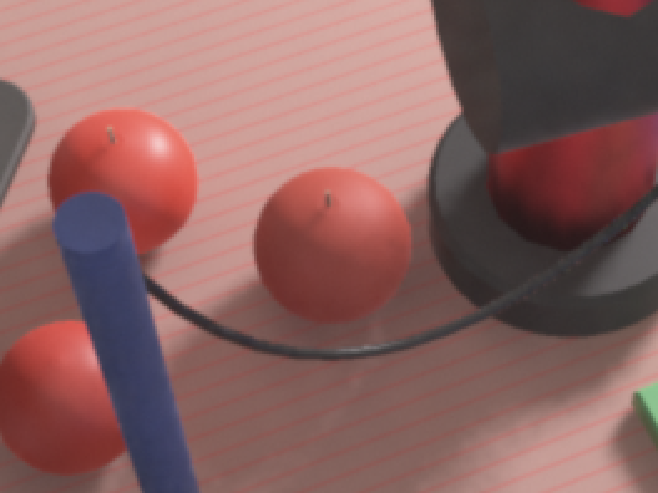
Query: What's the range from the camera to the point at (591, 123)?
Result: Roughly 71.6cm.
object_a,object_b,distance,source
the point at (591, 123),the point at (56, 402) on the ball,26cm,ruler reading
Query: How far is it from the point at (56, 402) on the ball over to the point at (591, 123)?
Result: It's 26cm.
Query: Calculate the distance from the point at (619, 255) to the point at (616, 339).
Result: Straight line: 4.4cm.
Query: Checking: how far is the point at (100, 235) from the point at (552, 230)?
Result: It comes to 36.9cm.
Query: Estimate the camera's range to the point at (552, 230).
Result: 82.9cm.
